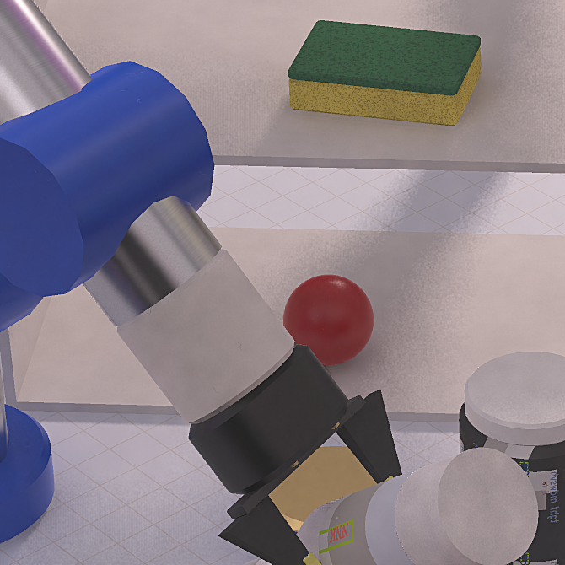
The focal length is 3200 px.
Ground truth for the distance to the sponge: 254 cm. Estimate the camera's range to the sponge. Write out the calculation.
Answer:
Distance = 254.0 cm, as given
Answer: 254.0 cm
